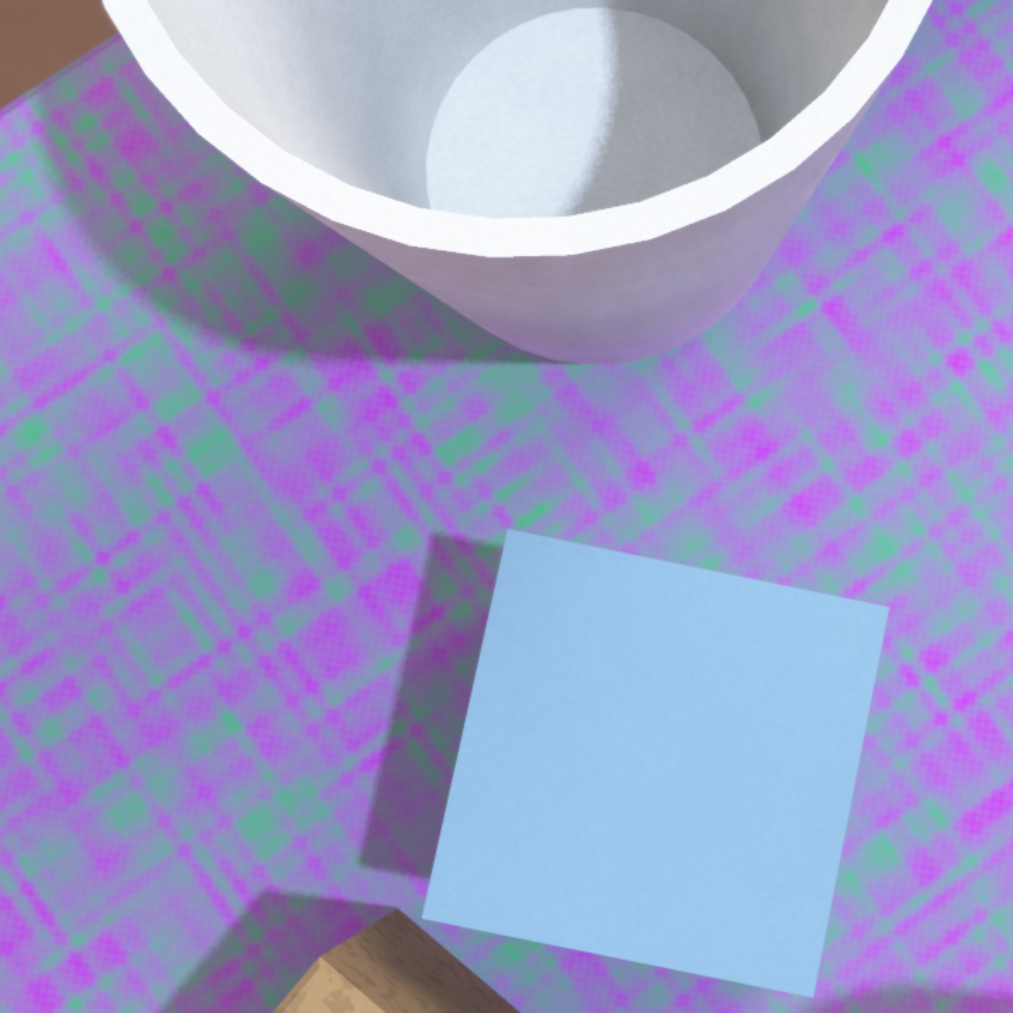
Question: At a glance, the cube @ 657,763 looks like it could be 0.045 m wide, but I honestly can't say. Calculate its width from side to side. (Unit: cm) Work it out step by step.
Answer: Depth: about 19.4 cm
Edge pixels: (465, 724), (850, 801)
Size in the image = sqrt((850 - 465)^2 + (801 - 724)^2) = 393 px
Focal length: about 1850 px
True size = depth * size in the image / focal length = 19.4 * 393 / 1850 = 4.1 cm
